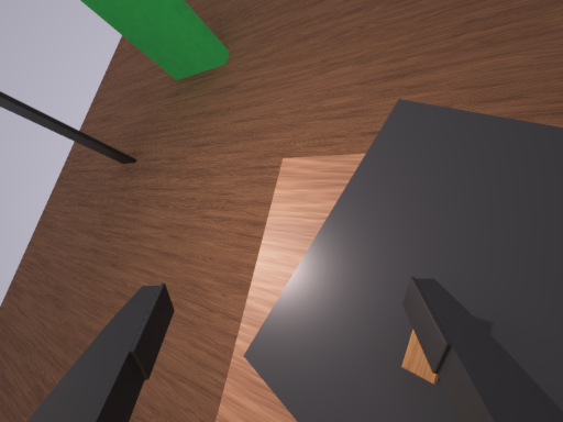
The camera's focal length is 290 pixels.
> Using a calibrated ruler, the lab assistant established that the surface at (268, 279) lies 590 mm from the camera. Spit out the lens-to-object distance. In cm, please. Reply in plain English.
The z-distance from the camera to the surface at (268, 279) is 59 centimetres.
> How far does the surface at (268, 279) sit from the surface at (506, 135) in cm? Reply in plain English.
Straight-line distance, the surface at (506, 135) to the surface at (268, 279): 47.8 centimetres.
